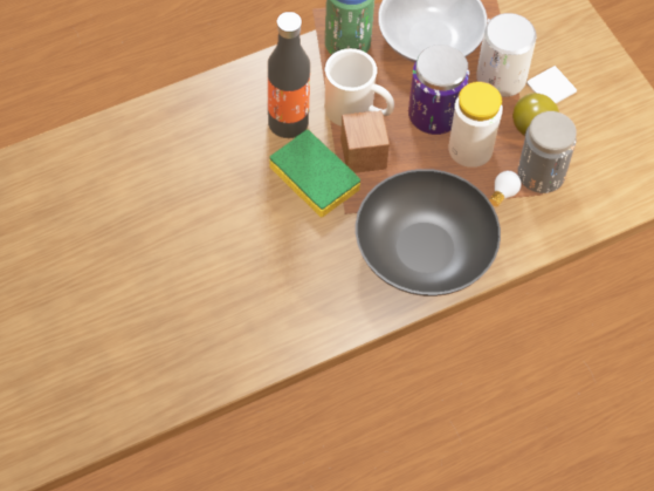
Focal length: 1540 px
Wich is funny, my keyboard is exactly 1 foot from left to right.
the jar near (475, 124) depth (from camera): 6.9 feet
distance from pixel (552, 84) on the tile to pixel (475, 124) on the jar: 0.7 feet
